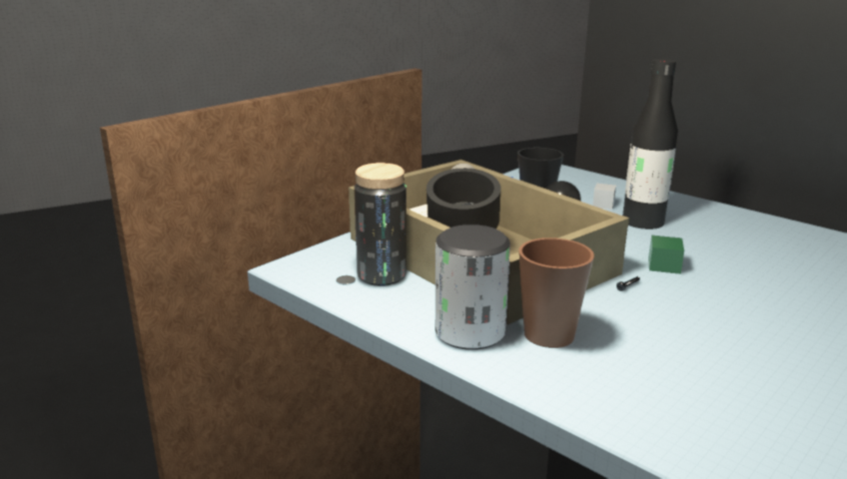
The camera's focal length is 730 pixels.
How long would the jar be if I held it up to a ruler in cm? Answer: 14.3 cm
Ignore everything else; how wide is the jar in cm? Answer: 5.7 cm
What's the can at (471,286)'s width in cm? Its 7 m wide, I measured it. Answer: About 7 cm, going by the photo. Is 7 m a typo?
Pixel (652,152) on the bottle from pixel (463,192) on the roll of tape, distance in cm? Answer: 26.8 cm
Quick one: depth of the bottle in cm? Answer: 99.9 cm
